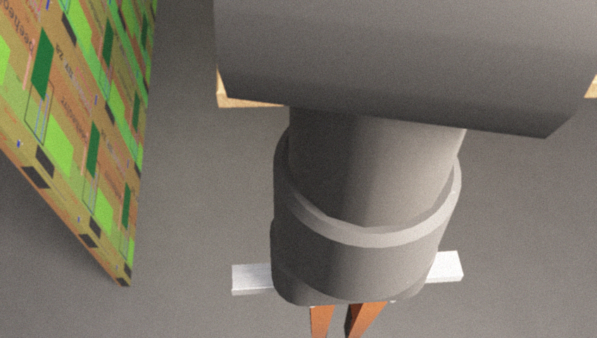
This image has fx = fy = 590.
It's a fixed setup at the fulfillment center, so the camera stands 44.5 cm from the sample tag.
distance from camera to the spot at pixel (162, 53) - 141.1 cm
